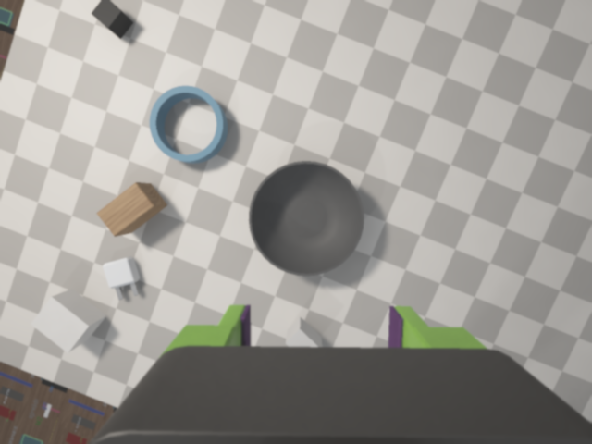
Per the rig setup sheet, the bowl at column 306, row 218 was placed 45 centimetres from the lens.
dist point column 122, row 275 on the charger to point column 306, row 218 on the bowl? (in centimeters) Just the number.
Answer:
27
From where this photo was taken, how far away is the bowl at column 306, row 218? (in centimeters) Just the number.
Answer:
45
